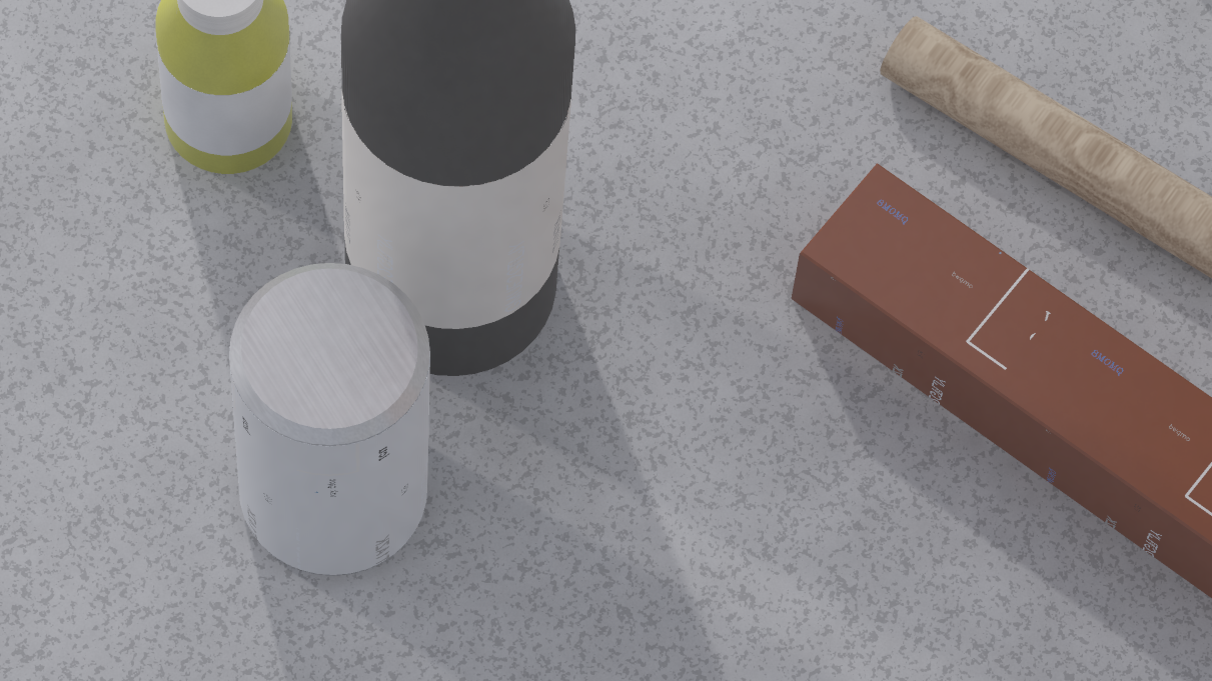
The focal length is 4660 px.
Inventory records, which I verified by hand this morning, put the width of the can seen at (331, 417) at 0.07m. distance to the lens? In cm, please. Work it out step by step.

Physical span = 7.0 cm, as given
Opposite edges: (234, 419), (428, 419)
Span in the image = 428 − 234 = 194 px
Depth = focal length × physical span / span in the image = 4660 × 7.0 / 194 = 168.1 cm
